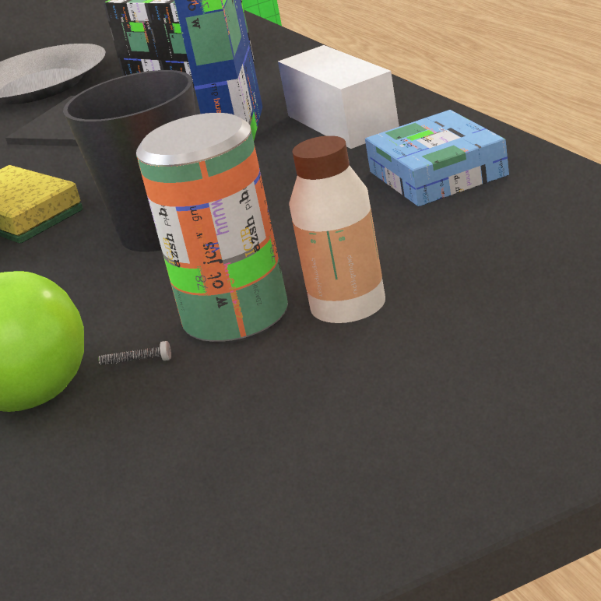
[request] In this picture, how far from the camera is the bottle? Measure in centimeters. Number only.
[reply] 64
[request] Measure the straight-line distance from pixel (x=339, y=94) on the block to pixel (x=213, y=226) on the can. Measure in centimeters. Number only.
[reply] 28
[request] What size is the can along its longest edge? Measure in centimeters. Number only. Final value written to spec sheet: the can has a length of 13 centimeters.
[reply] 13
